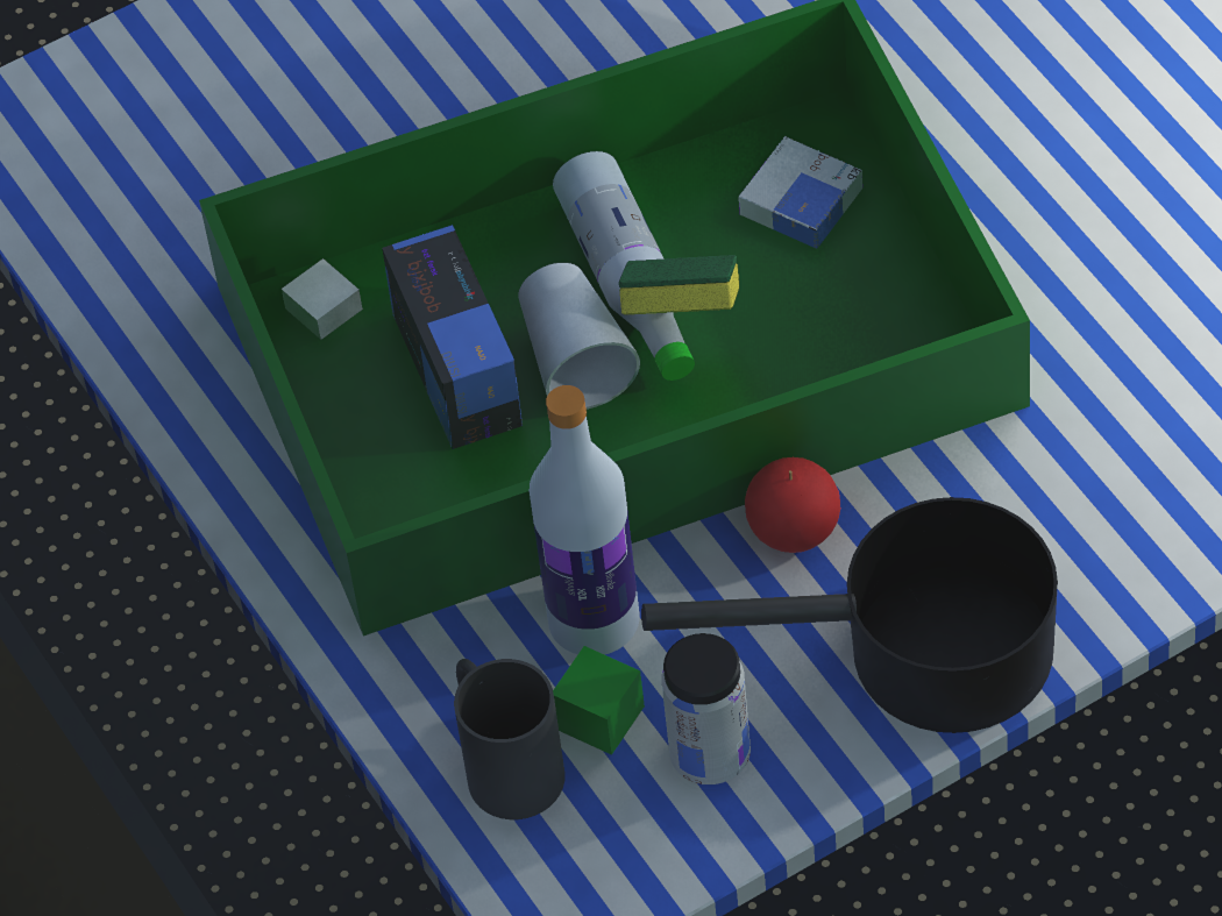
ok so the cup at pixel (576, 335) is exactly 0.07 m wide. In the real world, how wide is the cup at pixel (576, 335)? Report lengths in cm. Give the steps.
Physical span ≈ 7.0 cm (from the question)
Answer: 7.0 cm
